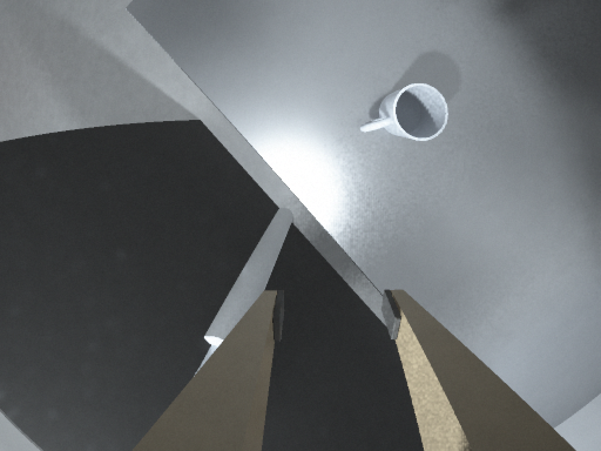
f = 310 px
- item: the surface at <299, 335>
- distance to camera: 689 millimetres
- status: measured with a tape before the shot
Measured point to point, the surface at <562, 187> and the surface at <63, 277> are 694 millimetres apart.
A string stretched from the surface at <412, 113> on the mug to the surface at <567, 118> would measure 247 millimetres.
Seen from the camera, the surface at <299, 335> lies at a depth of 689 millimetres.
